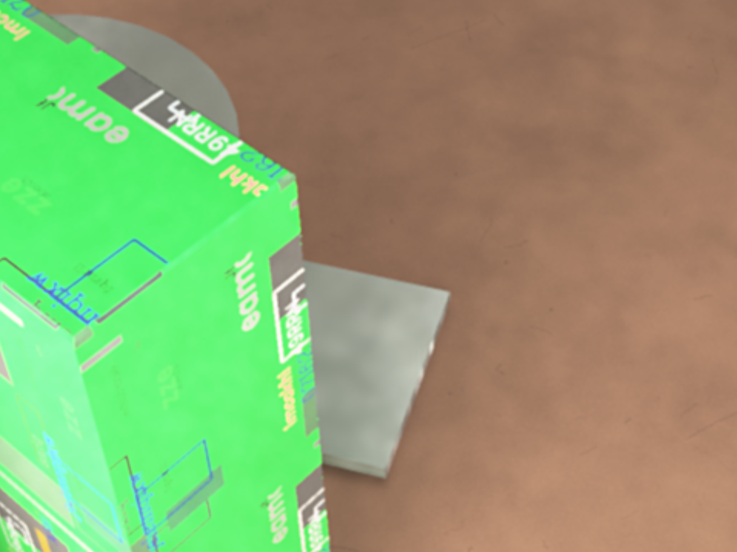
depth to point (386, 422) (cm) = 54
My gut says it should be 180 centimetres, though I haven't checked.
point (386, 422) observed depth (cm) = 54
